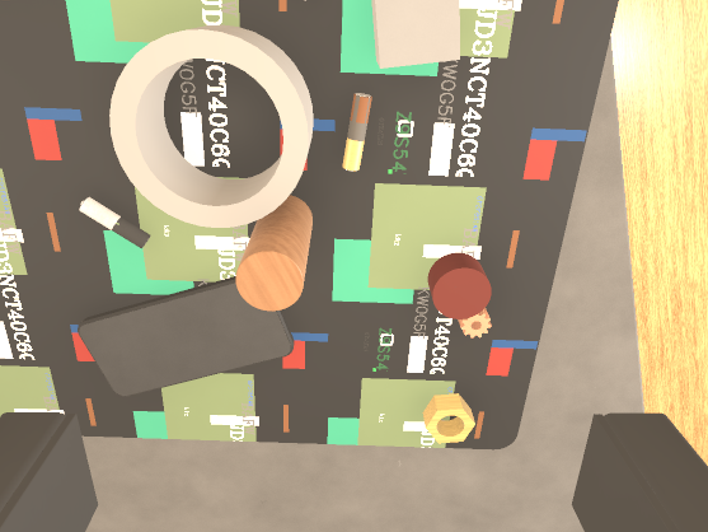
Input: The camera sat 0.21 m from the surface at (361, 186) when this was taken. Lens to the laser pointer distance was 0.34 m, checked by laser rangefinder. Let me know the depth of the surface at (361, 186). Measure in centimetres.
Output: 21 centimetres.
